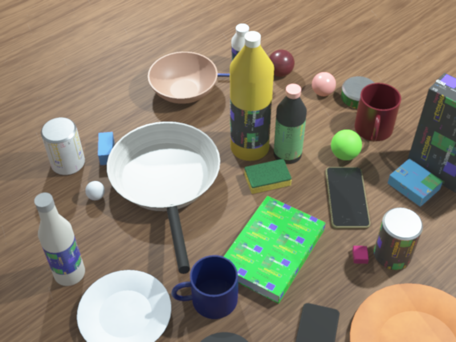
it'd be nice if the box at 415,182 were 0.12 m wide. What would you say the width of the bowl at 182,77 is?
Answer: 0.16 m
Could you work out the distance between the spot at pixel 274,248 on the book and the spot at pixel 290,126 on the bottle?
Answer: 0.26 m
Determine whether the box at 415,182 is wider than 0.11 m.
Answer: no
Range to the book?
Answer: 1.3 m
